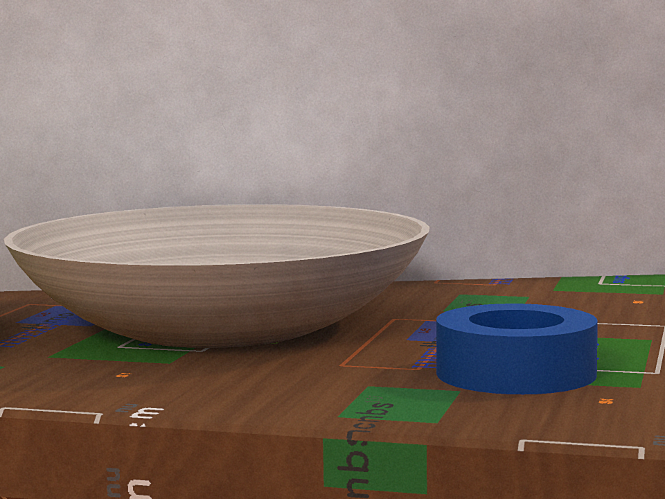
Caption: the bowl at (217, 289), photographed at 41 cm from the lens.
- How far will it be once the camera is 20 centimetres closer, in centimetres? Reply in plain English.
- Going by the figure you gave, it's 21 centimetres.
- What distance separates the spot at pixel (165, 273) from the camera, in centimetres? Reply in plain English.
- The spot at pixel (165, 273) sits 40.7 centimetres from the camera.
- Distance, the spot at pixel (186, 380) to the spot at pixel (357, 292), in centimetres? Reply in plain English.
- A straight line from the spot at pixel (186, 380) to the spot at pixel (357, 292) would be 6.4 centimetres long.
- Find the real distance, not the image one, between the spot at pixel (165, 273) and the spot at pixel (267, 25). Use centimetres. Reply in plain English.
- The distance from the spot at pixel (165, 273) to the spot at pixel (267, 25) is 16.7 centimetres.
